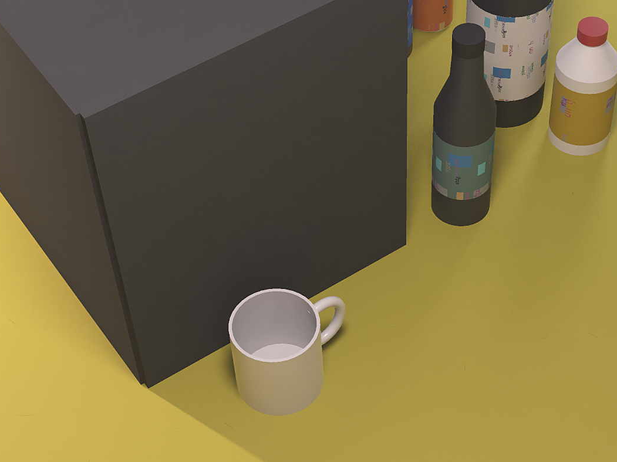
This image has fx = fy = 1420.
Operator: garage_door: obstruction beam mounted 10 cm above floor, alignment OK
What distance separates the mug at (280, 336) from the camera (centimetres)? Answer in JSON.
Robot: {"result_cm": 133.1}
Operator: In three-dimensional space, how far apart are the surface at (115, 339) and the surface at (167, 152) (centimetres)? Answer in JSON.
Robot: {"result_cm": 26.6}
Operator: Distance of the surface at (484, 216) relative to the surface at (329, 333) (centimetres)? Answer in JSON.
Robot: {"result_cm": 22.6}
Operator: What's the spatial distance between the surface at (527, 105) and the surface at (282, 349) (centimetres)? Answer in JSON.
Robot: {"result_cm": 39.1}
